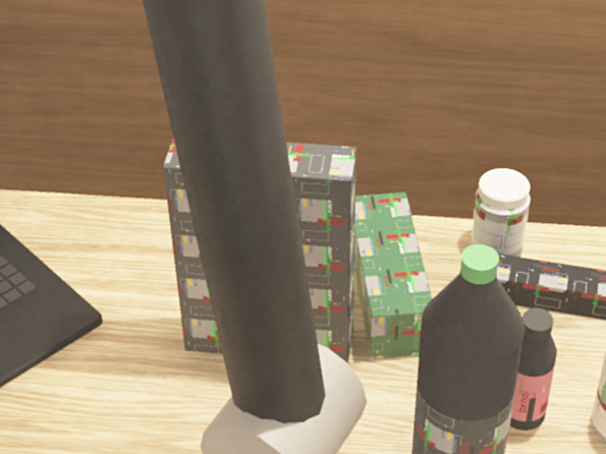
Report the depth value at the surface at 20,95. 182.3 cm
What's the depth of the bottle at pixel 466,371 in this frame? 102.3 cm
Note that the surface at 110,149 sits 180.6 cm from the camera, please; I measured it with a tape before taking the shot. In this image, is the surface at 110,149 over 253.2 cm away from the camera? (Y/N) N
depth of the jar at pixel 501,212 131.8 cm
